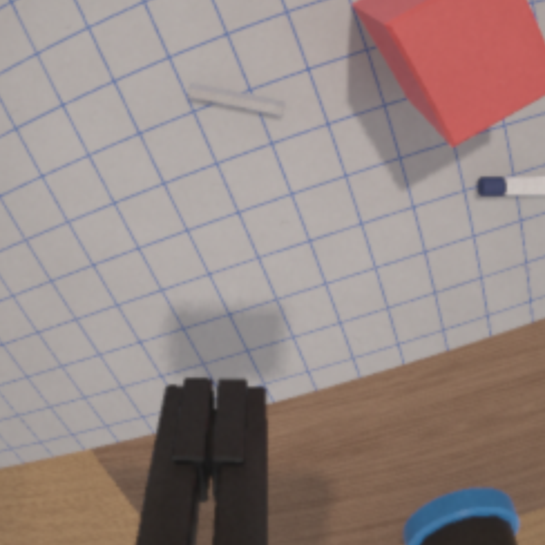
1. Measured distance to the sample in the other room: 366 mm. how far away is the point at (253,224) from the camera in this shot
272 mm
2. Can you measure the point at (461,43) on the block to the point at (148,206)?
158 mm
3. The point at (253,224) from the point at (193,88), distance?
71 mm
